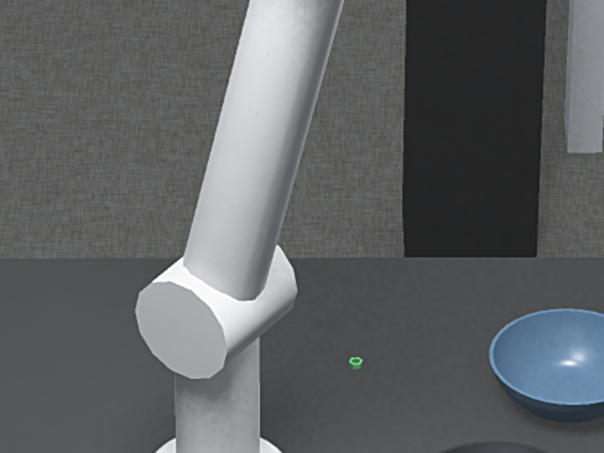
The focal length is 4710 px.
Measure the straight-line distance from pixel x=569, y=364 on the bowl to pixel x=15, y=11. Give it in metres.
Roughly 2.02 m

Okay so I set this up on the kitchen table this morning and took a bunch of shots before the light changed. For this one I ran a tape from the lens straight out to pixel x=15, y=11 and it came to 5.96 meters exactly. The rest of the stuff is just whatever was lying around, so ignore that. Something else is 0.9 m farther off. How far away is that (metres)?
6.86 m

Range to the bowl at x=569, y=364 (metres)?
Roughly 3.99 m

